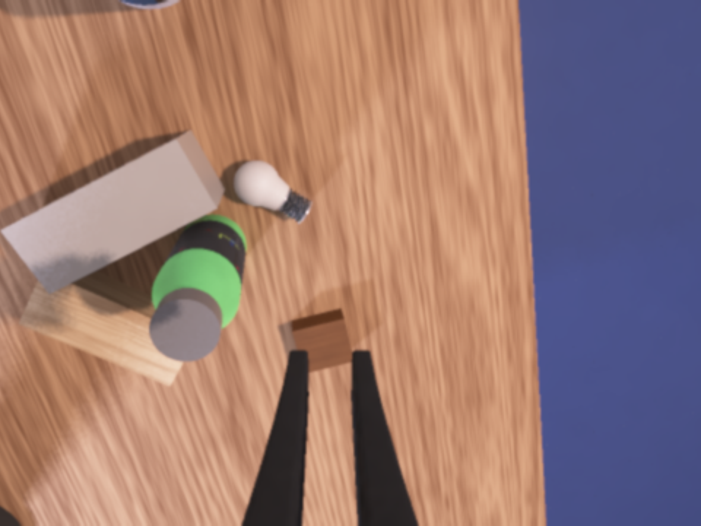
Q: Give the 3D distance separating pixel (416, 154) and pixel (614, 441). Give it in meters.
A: Approx. 1.426 m.
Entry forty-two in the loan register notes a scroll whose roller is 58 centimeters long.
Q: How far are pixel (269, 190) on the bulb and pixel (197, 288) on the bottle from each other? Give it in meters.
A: Approx. 0.092 m.
